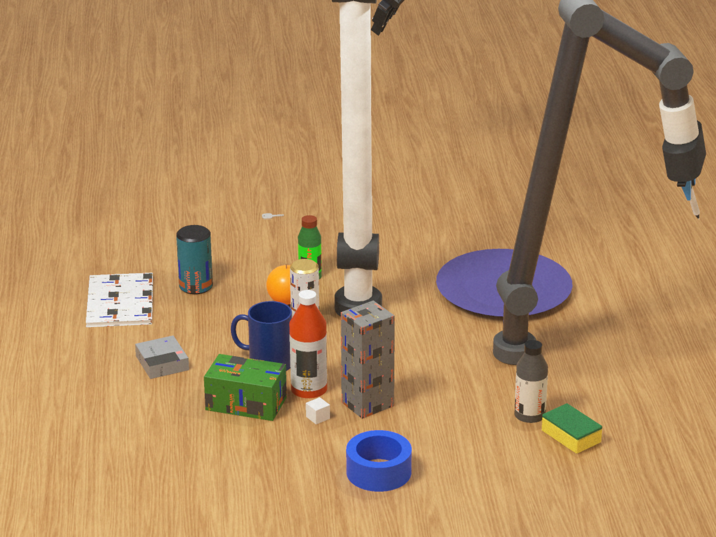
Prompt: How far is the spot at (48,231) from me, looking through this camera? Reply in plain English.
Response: Estimated at 12.9 ft.

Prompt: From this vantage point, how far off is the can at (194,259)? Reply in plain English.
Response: 12 ft, roughly.

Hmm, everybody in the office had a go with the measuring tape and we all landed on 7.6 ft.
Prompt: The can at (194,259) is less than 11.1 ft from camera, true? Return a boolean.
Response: true

